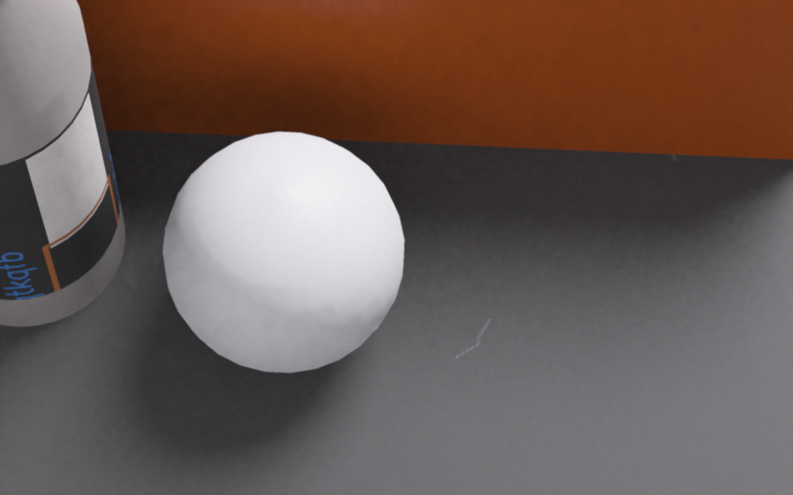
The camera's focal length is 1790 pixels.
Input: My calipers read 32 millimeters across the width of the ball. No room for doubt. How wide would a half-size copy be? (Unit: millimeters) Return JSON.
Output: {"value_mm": 16}
